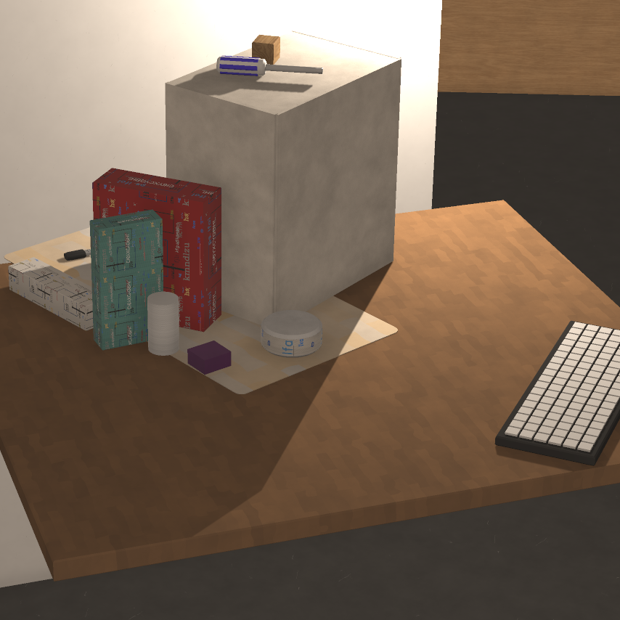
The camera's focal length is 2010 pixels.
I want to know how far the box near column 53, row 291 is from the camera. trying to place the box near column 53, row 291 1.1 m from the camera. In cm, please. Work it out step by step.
Physical size ≈ 5.9 cm
Opposite edges: (44, 308), (63, 272)
Size in the image = √((63 − 44)² + (308 − 272)²) = 41 px
Distance from the camera = focal length × physical size / size in the image = 2010 × 5.9 / 41 = 289.2 cm
